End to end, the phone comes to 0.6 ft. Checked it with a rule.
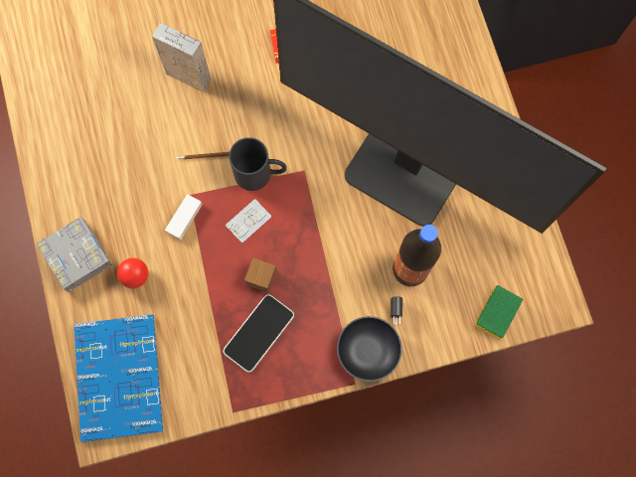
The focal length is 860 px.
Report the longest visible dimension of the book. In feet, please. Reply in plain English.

The span of the book along its longest direction is 0.9 ft.

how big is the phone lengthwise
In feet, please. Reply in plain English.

The true length of the phone, not its pixel size, is 0.6 ft.

